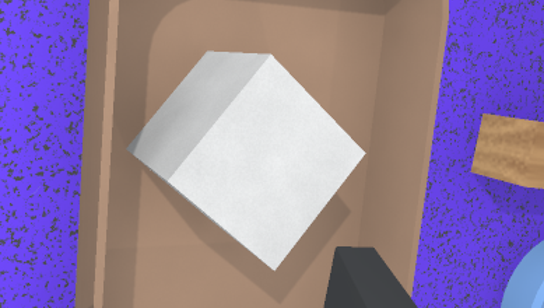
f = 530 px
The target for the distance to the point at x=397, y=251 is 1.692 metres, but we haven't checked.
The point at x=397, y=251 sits 0.269 metres from the camera.
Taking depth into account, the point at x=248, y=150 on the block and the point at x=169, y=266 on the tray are 0.086 metres apart.
